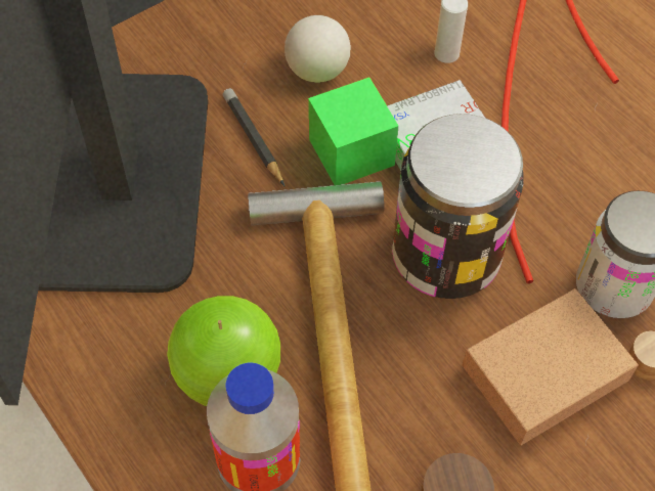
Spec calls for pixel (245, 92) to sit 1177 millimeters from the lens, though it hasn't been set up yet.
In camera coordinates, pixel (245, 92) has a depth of 984 millimeters.
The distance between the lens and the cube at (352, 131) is 893 millimeters.
